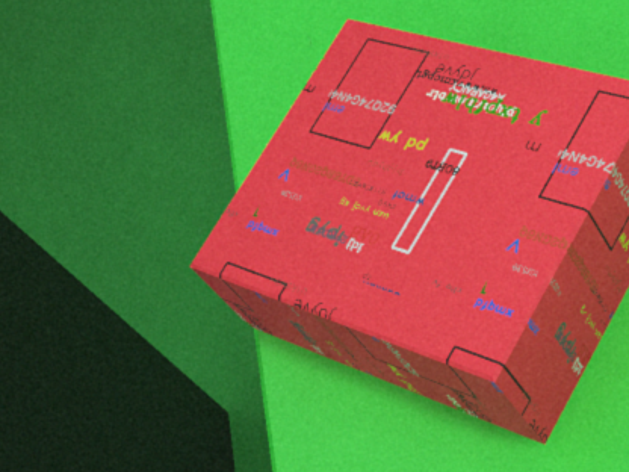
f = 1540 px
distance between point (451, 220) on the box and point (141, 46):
1335 mm.
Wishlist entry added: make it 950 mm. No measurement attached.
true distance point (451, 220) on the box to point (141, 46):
1335 mm.
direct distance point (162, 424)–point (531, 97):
881 mm.
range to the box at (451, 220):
354 mm.
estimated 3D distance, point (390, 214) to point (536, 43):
82 mm.
